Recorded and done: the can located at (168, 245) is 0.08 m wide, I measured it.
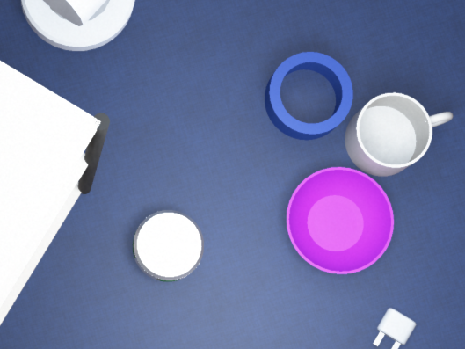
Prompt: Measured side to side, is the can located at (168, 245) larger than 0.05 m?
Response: Yes.

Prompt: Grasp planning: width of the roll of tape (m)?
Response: 0.1 m.

